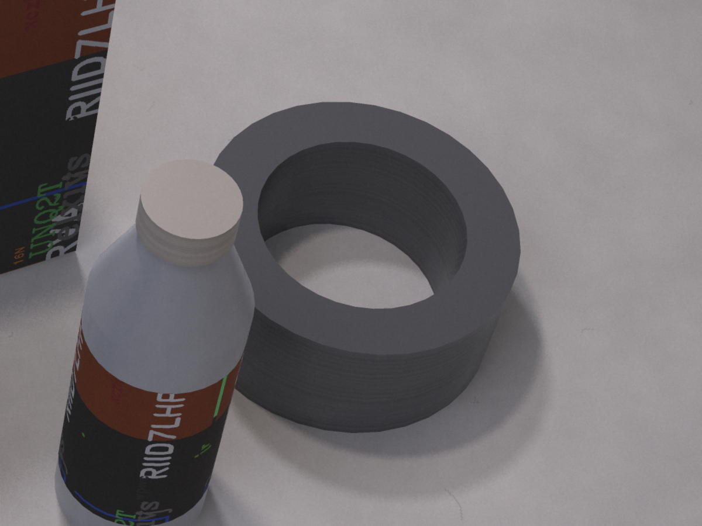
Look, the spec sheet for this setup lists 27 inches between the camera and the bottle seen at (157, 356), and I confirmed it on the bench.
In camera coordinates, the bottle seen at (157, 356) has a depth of 27 inches.
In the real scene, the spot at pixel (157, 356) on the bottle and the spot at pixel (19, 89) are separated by 4.7 inches, point to point.
